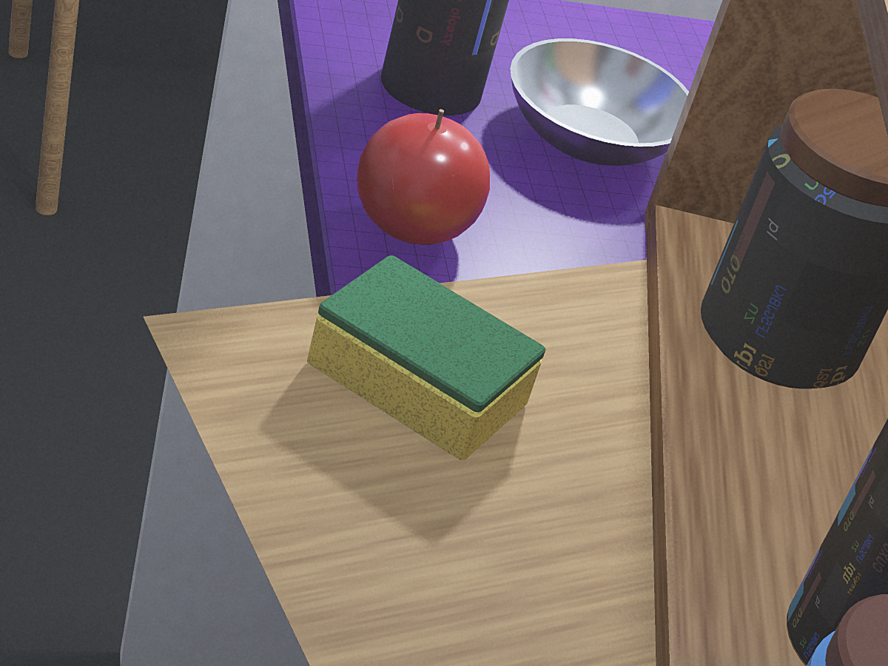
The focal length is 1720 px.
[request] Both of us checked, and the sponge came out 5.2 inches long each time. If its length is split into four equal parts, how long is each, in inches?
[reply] 1.3 inches
